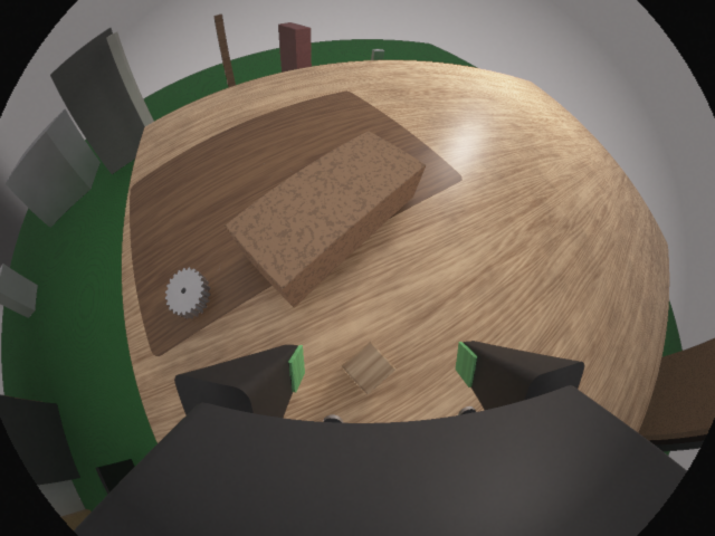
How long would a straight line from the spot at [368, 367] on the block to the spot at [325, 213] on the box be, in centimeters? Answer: 13.4cm.
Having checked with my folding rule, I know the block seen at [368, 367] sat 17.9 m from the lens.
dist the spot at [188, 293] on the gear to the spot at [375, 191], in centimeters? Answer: 21.4cm.
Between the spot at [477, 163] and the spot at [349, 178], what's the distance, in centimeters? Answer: 26.2cm.
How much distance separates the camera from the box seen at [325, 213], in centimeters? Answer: 20.5cm.
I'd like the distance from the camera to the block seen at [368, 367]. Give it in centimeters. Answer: That 17.9 m doesn't fit this picture. I'd estimate 17.9cm.
